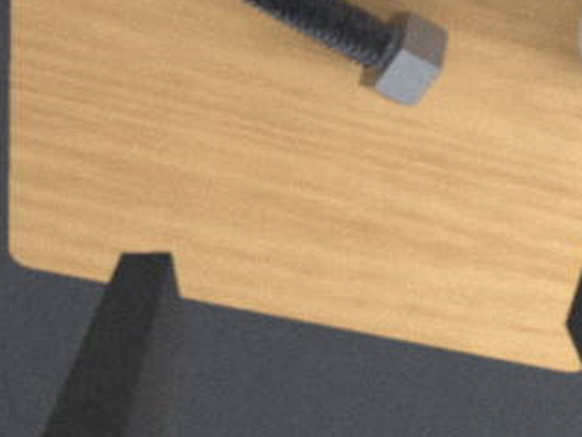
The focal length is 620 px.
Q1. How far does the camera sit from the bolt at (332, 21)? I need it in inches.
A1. About 6.8 inches

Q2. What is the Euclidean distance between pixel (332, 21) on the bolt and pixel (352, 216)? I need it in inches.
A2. About 3.6 inches

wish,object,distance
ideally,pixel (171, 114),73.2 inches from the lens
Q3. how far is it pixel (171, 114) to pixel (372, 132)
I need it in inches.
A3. About 2.8 inches

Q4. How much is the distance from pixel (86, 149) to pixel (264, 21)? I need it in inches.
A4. About 3.3 inches

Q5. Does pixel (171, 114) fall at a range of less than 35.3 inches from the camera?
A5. Yes

